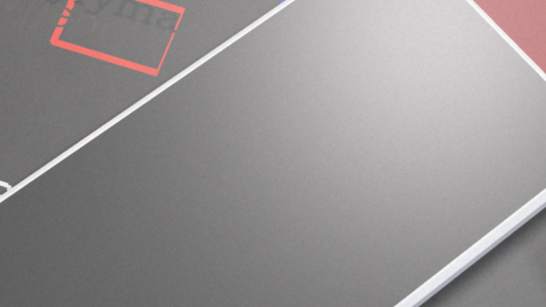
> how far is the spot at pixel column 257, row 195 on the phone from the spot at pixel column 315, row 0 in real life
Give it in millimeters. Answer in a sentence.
Taking depth into account, the spot at pixel column 257, row 195 on the phone and the spot at pixel column 315, row 0 are 52 mm apart.
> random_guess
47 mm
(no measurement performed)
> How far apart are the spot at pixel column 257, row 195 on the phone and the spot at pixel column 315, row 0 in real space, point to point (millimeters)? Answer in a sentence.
Taking depth into account, the spot at pixel column 257, row 195 on the phone and the spot at pixel column 315, row 0 are 52 mm apart.
